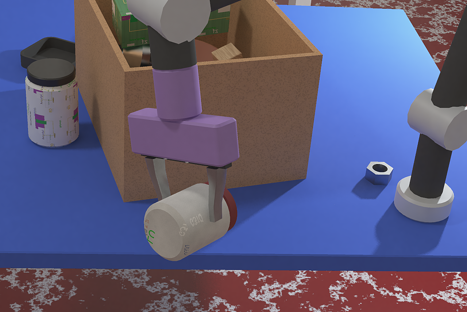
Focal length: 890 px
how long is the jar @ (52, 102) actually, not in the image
0.5 feet.

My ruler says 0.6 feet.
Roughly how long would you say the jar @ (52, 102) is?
0.6 feet.

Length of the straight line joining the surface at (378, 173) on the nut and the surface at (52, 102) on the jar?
2.2 feet.

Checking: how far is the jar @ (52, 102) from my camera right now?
5.8 feet.

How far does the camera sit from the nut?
5.9 feet.

